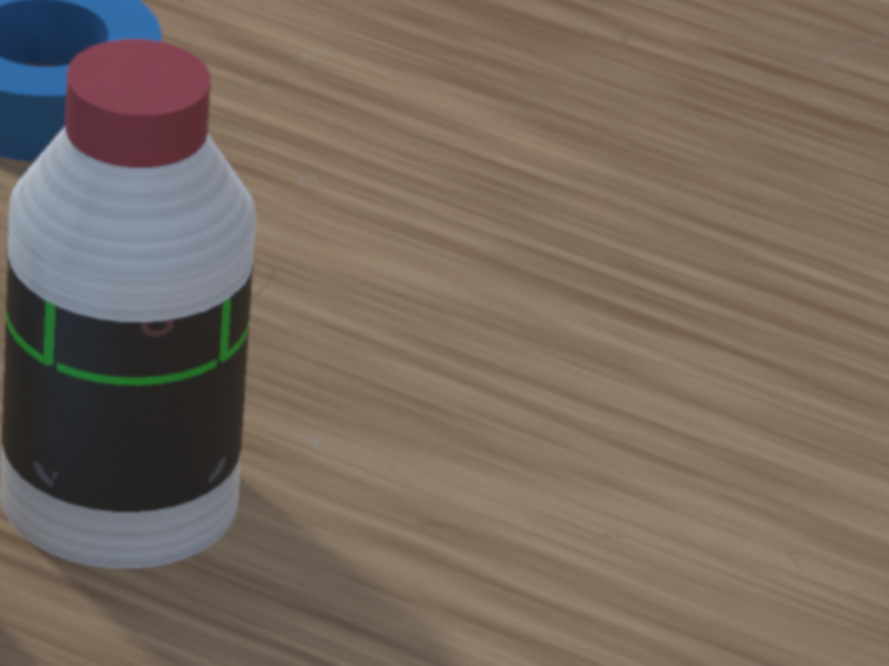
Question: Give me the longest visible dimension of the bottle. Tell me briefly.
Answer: About 116 mm.

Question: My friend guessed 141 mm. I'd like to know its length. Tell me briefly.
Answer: around 116 mm

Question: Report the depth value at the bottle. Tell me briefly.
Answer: Depth: 1088 mm.

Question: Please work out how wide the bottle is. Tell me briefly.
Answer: 51 mm wide.

